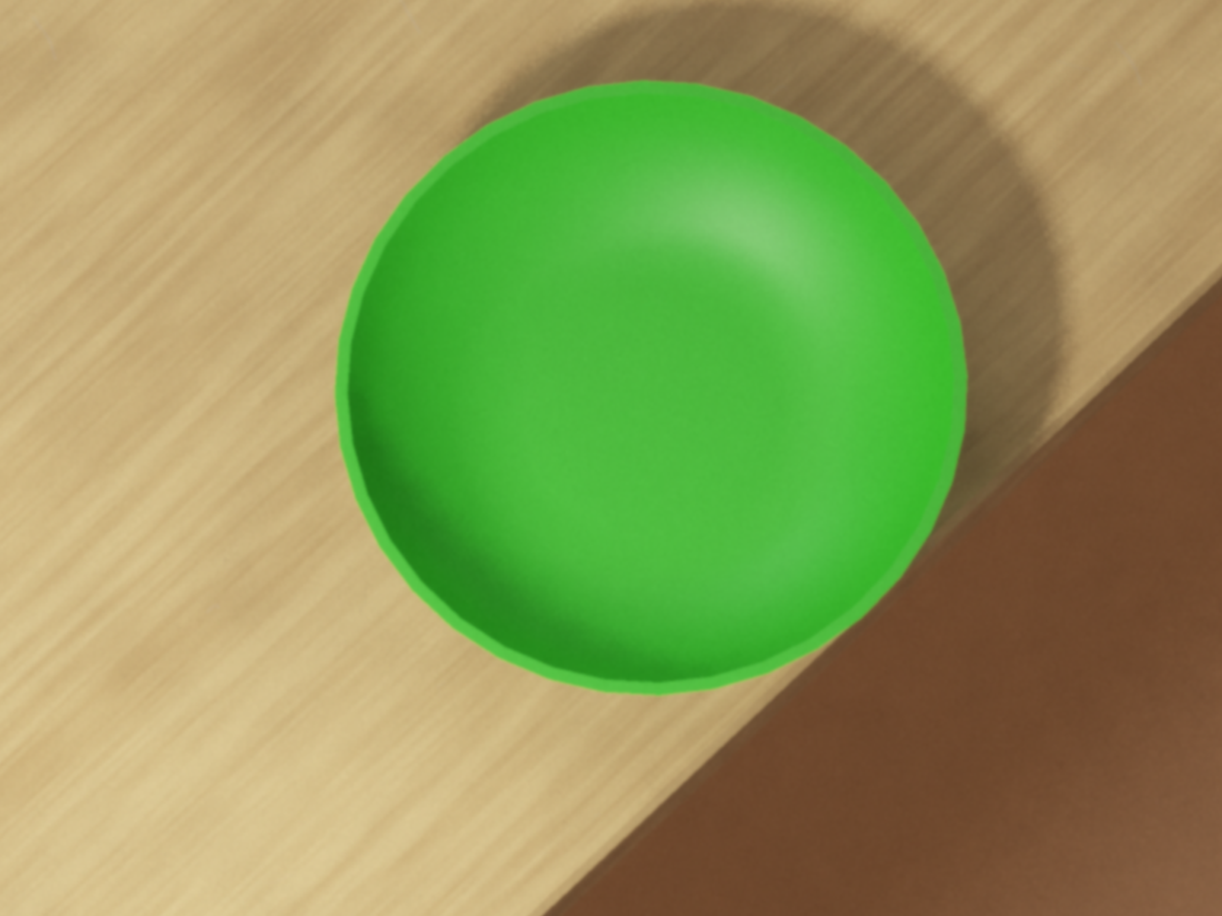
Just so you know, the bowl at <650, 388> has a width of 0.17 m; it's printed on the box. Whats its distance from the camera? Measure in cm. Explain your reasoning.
Real span = 17.0 cm (your figure)
Opposite edges: (370, 528), (930, 248)
Apparent span = sqrt((930 - 370)^2 + (528 - 248)^2) = 626 px
Focal length ≈ 6260 px
Distance from the camera = focal length * real span / apparent span = 6260 * 17.0 / 626 = 170.0 cm
